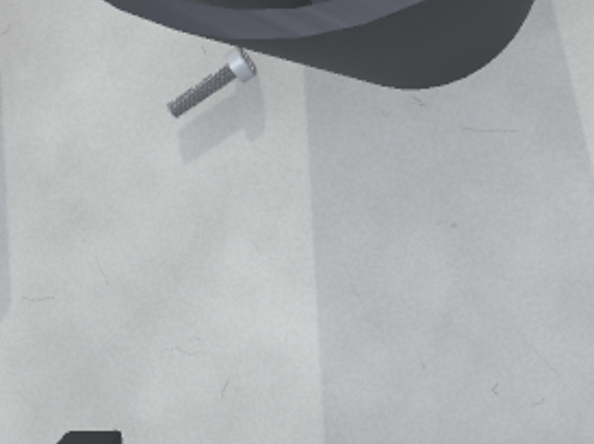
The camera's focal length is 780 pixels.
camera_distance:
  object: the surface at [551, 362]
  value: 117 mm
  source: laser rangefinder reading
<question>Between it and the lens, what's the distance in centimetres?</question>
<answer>11.7 centimeters</answer>
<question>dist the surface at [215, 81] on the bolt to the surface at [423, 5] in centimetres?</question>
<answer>7.8 centimeters</answer>
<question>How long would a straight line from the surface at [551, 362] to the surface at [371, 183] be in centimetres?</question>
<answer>4 centimeters</answer>
